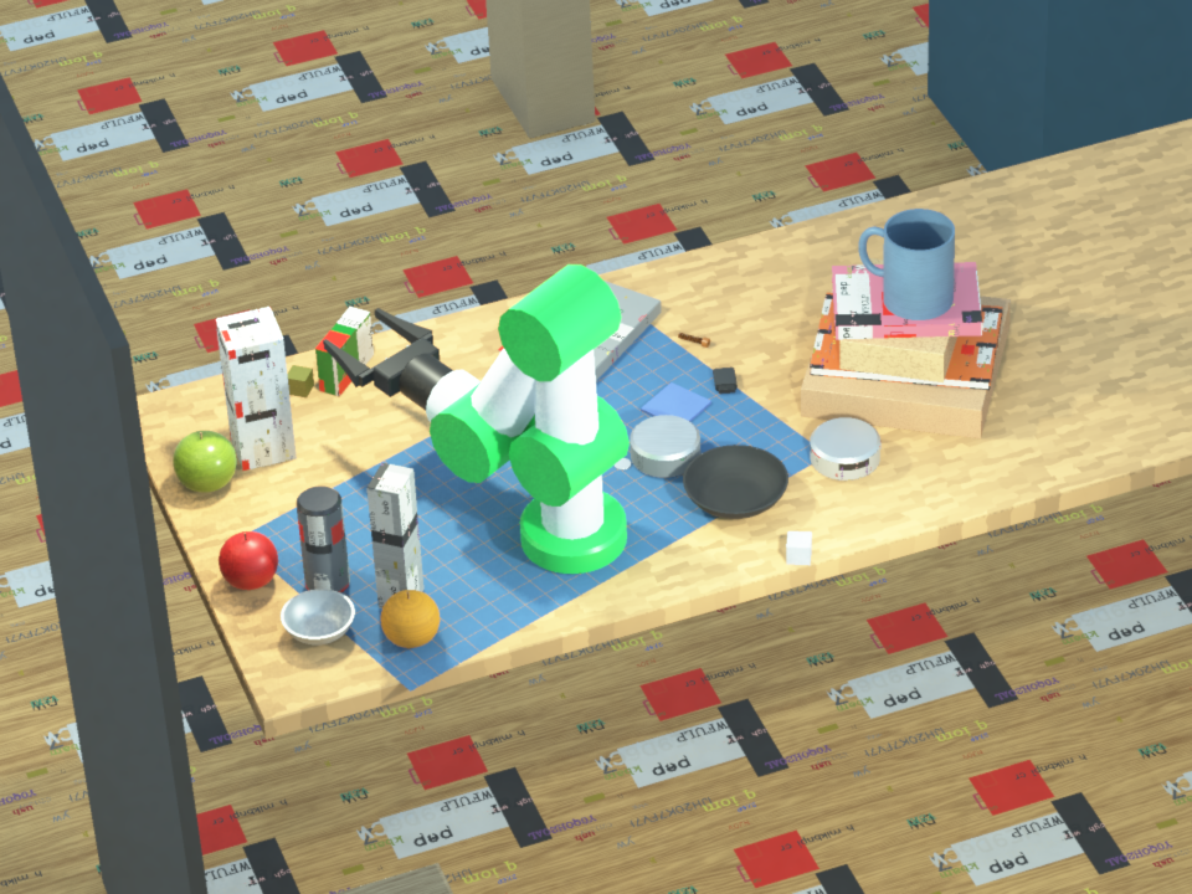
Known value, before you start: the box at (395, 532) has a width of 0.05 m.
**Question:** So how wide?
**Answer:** 0.05 m

